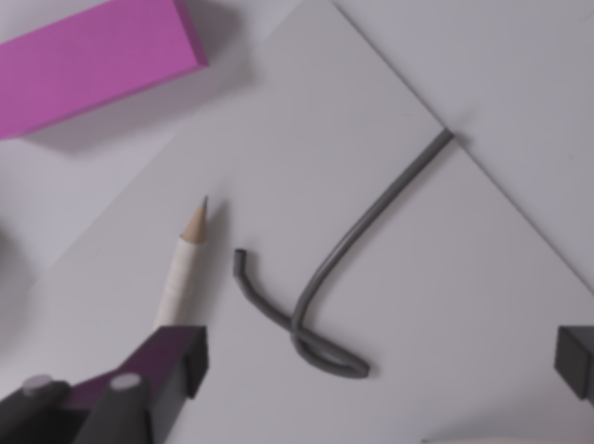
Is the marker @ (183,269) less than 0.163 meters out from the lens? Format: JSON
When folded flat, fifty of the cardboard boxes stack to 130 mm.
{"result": false}
